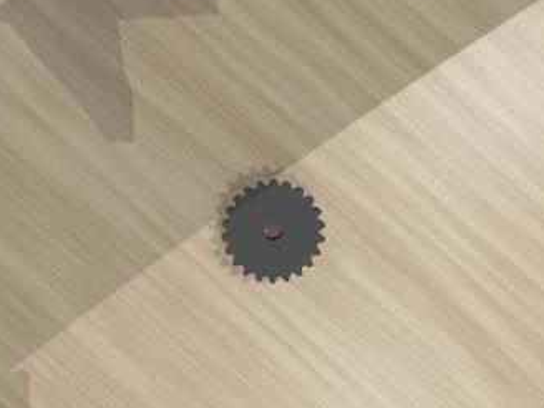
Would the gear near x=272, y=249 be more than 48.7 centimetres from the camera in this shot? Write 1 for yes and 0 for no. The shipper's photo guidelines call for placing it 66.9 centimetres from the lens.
0
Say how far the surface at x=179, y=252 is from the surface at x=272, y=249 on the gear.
4.3 centimetres
